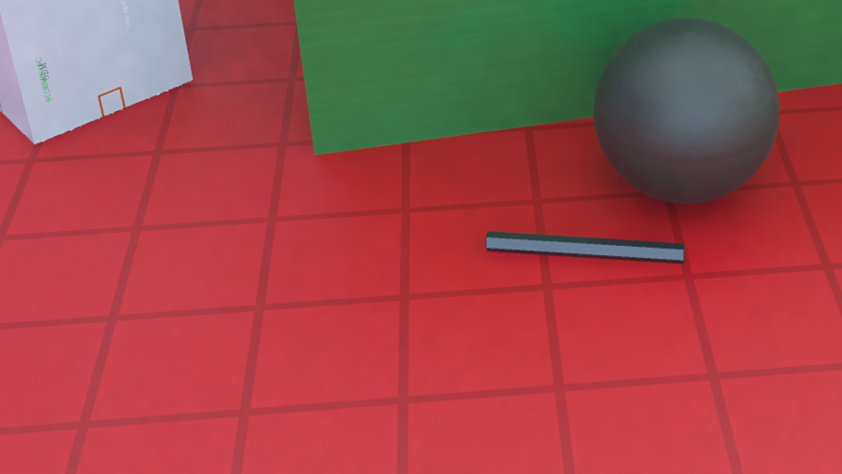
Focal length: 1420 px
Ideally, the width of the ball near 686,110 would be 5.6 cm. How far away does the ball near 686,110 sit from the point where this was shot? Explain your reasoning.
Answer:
Actual span ≈ 6.4 cm
Opposite edges: (594, 110), (779, 110)
Span in the image = 779 - 594 = 185 px
Depth = focal length × actual span / span in the image = 1420 × 6.4 / 185 = 49.1 cm
